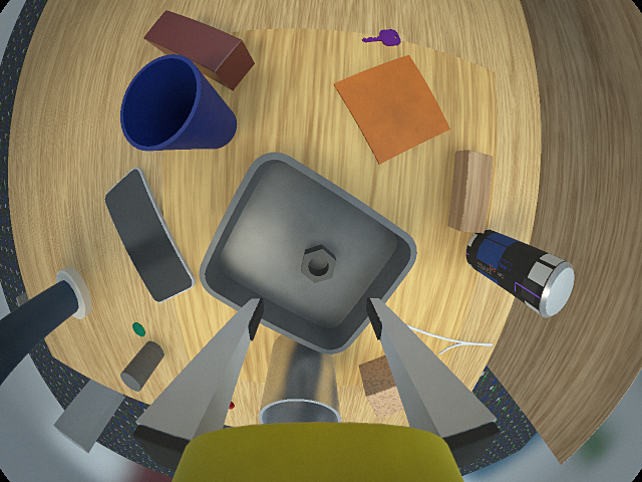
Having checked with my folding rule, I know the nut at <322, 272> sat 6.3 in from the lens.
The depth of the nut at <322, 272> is 6.3 in.
